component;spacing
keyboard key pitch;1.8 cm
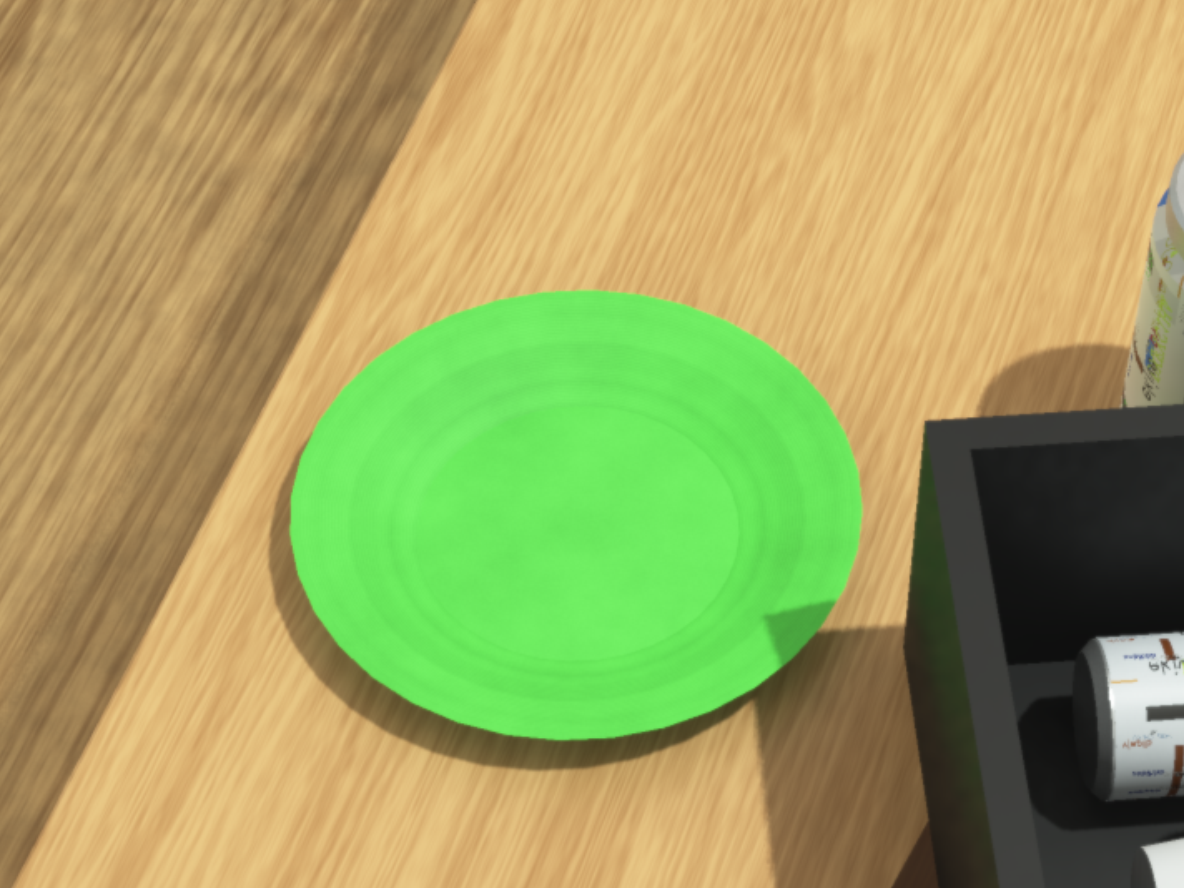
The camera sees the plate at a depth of 104.7 cm.
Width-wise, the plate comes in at 19.7 cm.
